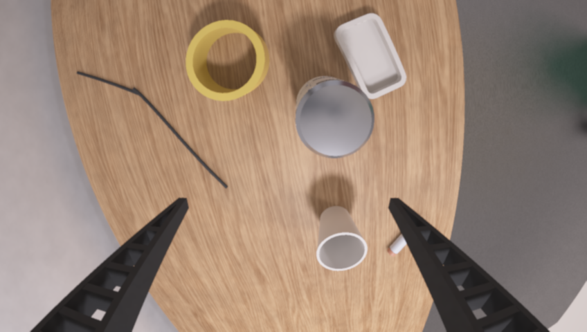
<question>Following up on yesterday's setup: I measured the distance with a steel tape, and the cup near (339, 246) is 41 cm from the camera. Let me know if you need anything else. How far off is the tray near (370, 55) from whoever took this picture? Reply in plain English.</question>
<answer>The scene depth at the tray near (370, 55) is 33.3 cm.</answer>
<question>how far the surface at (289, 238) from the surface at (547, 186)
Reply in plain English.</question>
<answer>The direct distance between the surface at (289, 238) and the surface at (547, 186) works out to 233.5 cm.</answer>
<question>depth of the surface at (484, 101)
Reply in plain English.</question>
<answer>The distance from the camera to the surface at (484, 101) is 118.1 cm.</answer>
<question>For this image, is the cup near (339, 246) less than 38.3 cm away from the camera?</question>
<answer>no</answer>
